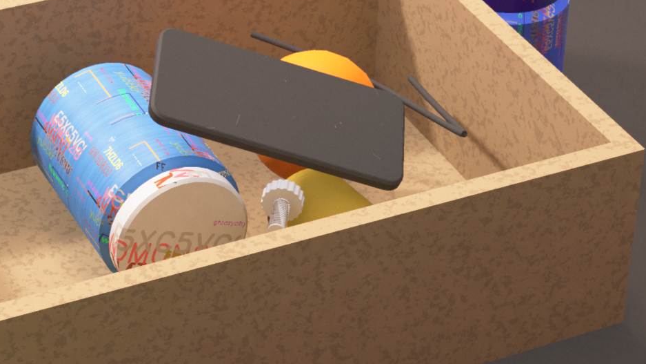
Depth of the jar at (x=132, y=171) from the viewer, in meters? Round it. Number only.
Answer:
1.27
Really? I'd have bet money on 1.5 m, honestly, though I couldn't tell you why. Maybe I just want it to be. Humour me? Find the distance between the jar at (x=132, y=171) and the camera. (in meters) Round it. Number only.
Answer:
1.27
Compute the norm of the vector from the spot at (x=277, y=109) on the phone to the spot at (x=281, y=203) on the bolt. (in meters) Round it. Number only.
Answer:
0.05
